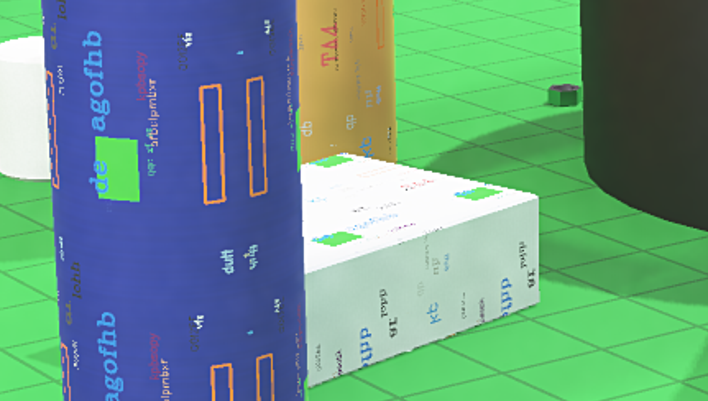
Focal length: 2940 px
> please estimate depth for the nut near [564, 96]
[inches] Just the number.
37
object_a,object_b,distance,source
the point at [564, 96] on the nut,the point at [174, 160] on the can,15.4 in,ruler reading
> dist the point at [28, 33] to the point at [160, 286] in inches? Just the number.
20.5
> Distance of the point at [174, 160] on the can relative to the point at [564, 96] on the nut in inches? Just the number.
15.4
